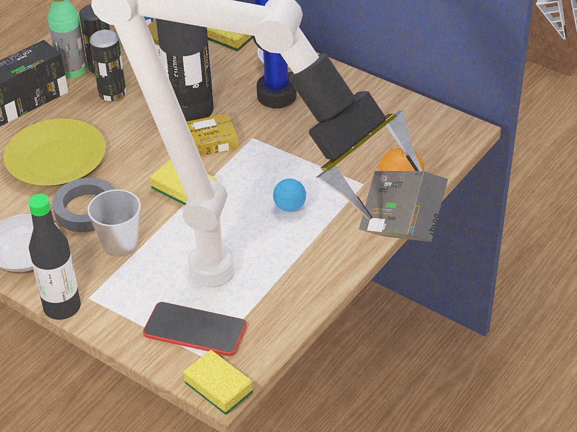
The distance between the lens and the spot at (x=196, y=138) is 2.25 m.
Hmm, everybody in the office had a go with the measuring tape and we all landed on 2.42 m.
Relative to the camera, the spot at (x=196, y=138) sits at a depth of 2.42 m.
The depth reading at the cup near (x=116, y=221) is 2.26 m.
